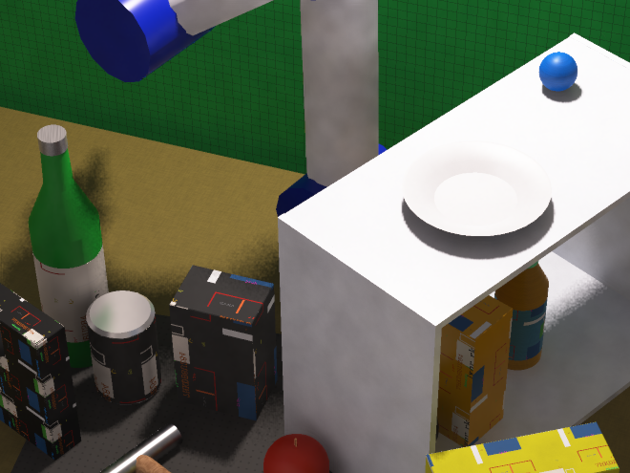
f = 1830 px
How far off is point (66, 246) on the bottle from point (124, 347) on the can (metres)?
Around 0.12 m.
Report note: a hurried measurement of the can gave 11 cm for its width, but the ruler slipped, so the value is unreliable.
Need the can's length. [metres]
Around 0.12 m.
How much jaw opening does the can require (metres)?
Around 0.07 m.
